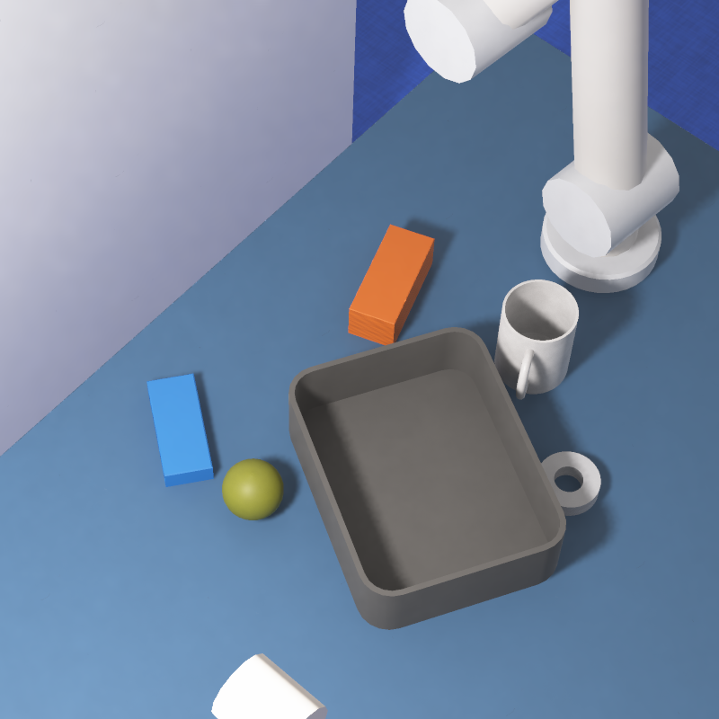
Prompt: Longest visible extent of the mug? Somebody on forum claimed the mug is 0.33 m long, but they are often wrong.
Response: 0.13 m

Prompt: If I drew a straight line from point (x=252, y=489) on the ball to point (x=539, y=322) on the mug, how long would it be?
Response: 0.4 m

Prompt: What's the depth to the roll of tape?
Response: 2.13 m

